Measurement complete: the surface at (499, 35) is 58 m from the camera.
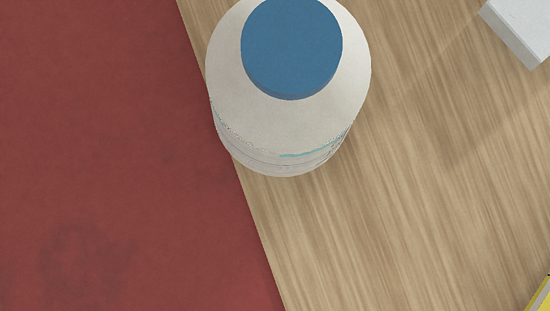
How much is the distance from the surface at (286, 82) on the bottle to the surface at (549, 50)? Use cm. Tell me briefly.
roughly 16 cm
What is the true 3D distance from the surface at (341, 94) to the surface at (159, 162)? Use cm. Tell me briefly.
Approximately 13.2 cm.
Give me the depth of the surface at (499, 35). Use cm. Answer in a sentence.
Roughly 58.5 cm. The 58 m figure must have the wrong number or unit.
